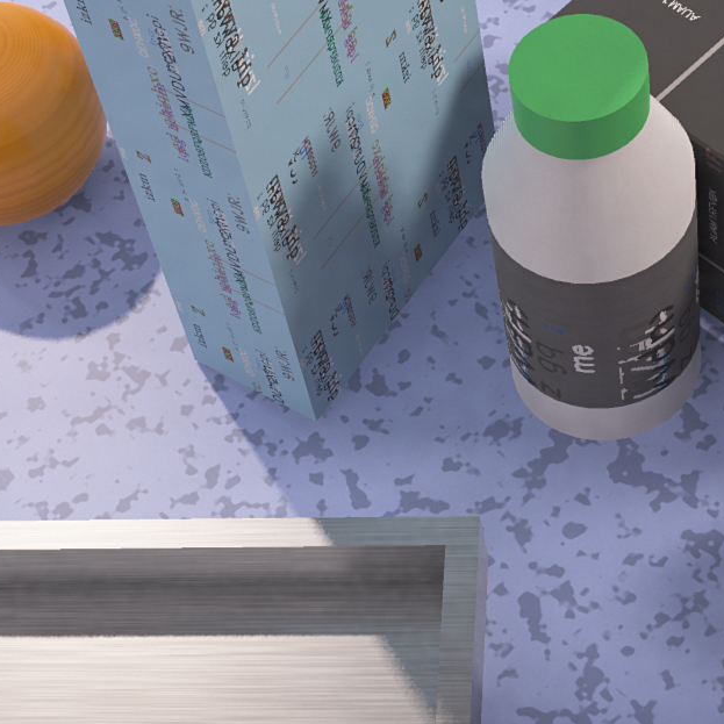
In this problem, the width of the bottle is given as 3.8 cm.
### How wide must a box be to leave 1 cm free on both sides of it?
That comes to 5.8 cm.

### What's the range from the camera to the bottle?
Depth: 41.3 cm.

